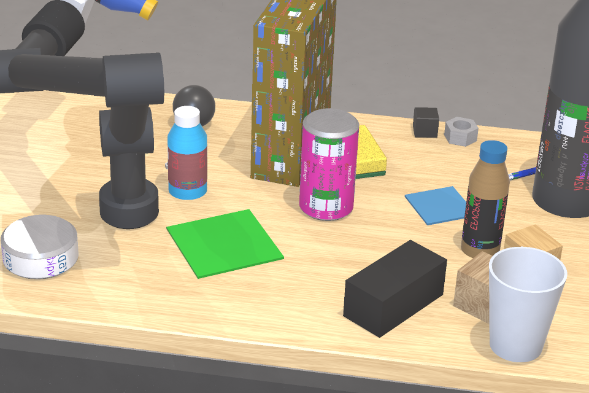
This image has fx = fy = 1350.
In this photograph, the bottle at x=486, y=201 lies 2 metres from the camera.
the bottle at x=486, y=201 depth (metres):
2
